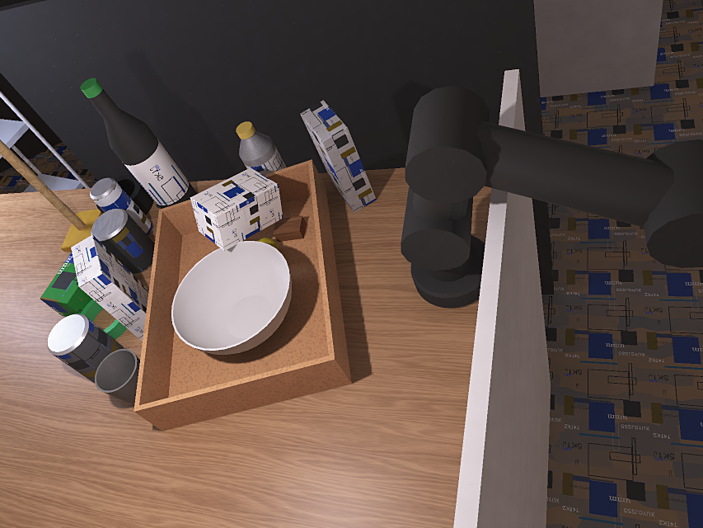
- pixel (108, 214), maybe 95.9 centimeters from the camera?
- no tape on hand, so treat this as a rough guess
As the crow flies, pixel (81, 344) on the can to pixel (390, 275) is 48.6 centimeters.
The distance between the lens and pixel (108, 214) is 105.6 centimeters.
